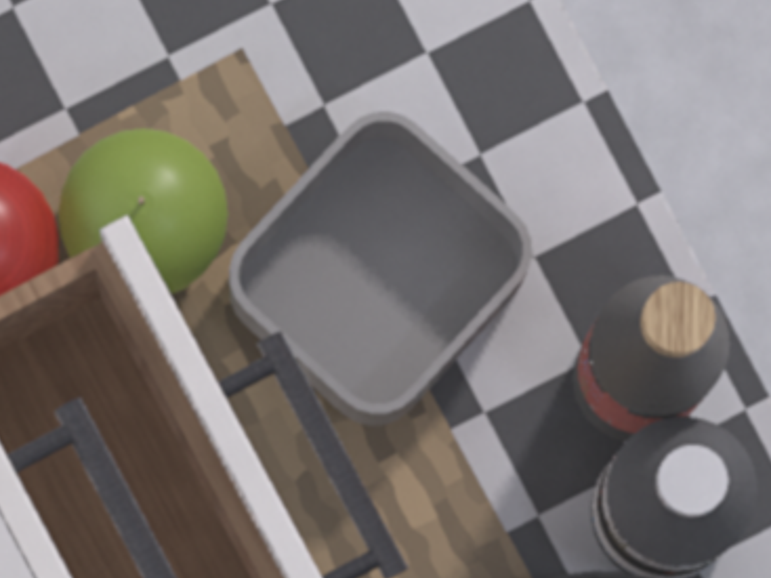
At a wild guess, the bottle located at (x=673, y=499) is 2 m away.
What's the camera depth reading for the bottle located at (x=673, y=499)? I'd say 2.25 m.
